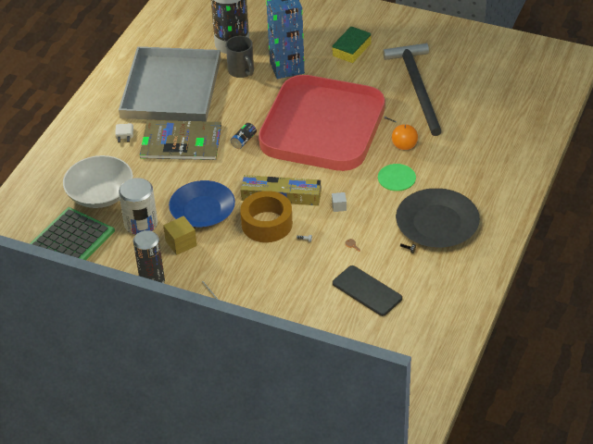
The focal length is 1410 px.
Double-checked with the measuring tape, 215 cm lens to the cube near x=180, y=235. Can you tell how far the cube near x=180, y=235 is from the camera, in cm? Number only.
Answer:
215
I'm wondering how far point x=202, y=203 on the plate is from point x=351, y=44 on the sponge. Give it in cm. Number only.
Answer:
44
